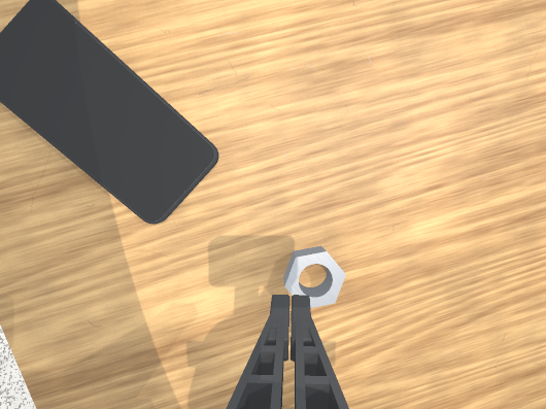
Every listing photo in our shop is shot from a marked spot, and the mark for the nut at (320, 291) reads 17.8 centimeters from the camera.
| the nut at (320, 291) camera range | 17.8 centimeters |
